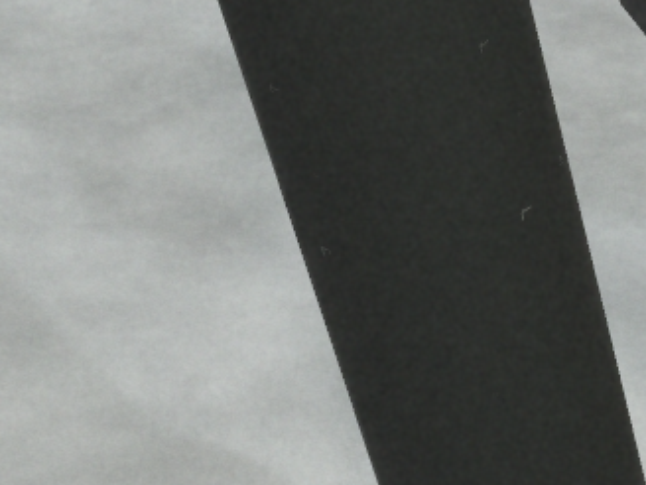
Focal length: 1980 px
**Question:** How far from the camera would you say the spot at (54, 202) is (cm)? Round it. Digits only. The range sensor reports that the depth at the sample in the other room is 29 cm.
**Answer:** 71

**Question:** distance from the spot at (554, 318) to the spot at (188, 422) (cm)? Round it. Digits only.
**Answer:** 33

